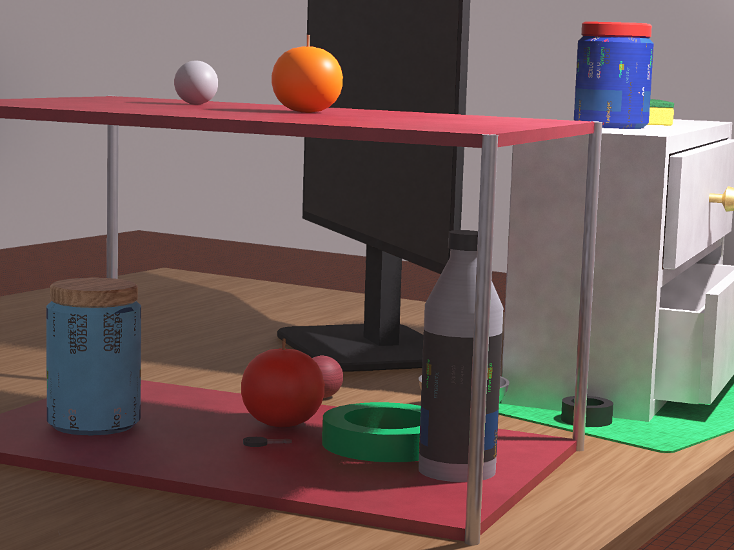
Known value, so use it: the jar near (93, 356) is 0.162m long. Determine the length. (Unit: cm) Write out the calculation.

Real size ≈ 16.2 cm (as stated)
So the length is 16.2 cm.
